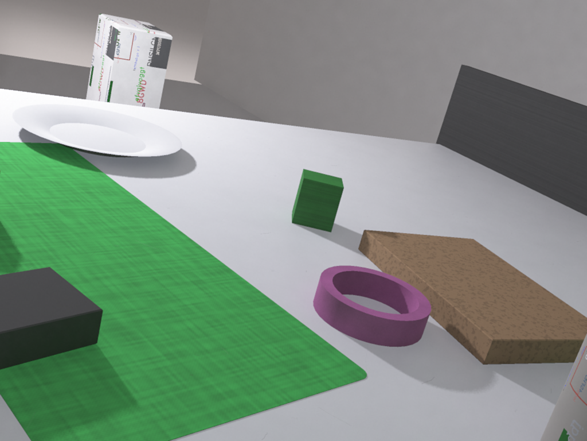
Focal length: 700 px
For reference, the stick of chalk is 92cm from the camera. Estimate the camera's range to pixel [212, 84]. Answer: Roughly 531.2cm.
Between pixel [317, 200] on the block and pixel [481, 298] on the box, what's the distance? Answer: Roughly 21.5cm.
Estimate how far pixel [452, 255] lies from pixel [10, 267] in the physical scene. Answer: Roughly 43.4cm.
